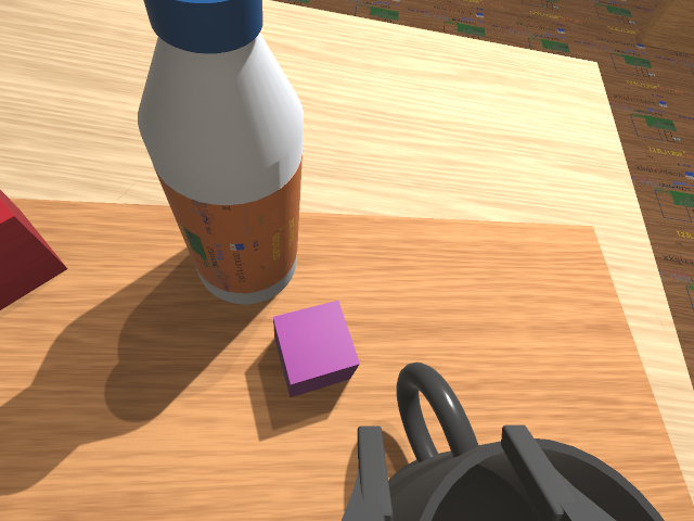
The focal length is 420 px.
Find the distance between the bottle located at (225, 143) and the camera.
roughly 12.6 cm
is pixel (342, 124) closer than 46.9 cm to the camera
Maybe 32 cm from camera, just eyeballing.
yes
